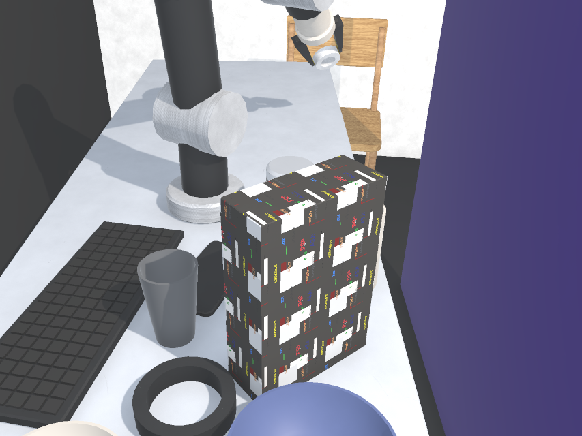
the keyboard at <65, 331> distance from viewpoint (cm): 63.7
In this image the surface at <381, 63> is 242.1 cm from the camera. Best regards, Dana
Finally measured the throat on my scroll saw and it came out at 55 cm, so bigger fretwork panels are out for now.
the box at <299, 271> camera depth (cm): 52.4
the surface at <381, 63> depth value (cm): 242.1
